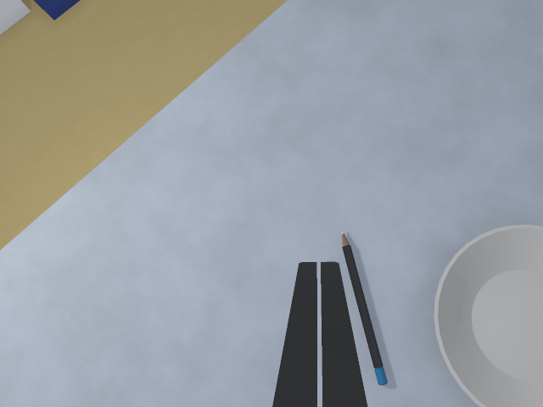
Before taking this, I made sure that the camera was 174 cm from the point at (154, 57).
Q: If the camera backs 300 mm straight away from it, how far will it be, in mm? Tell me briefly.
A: It works out to 2040 mm.
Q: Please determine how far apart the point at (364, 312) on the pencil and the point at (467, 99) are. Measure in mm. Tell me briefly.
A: I get 276 mm.
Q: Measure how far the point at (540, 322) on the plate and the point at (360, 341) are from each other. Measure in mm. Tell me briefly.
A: Straight line: 175 mm.
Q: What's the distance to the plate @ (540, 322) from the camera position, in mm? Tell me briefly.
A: That's 396 mm.
